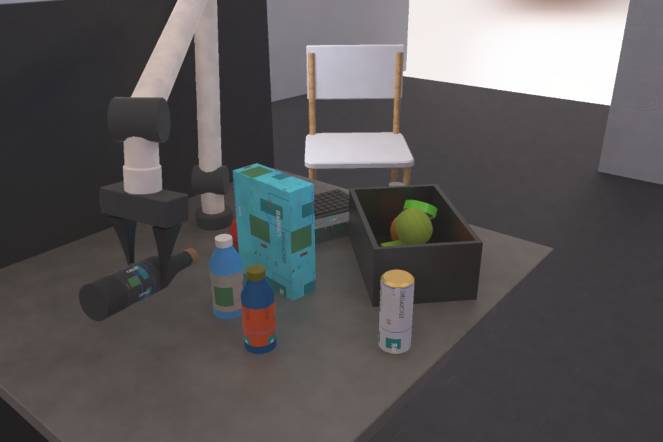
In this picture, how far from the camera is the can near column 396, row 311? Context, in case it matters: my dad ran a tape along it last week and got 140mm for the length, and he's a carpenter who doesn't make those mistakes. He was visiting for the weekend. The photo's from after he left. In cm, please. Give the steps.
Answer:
Actual size = 14.0 cm (as stated)
Opposite edges: (394, 354), (397, 270)
Size in the image = √((397 - 394)² + (354 - 270)²) = 84 px
Focal length ≈ 610 px
Depth = focal length × actual size / size in the image = 610 × 14.0 / 84 = 101.7 cm
